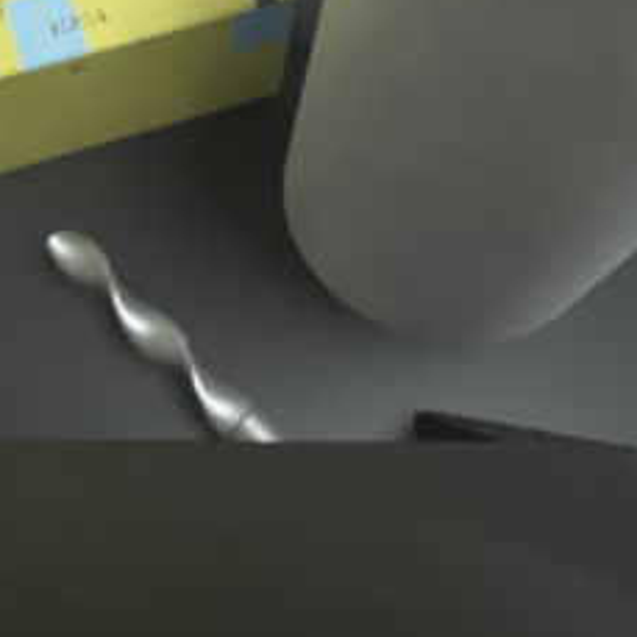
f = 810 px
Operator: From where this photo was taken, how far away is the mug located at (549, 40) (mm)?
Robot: Around 101 millimeters.
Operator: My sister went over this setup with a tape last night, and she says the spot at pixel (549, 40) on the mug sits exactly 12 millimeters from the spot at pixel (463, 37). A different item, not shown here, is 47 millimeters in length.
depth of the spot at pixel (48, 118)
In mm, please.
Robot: Around 190 millimeters.
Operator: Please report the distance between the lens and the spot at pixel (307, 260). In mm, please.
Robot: Around 207 millimeters.
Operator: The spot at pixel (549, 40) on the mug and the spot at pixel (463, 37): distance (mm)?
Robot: 12 millimeters.
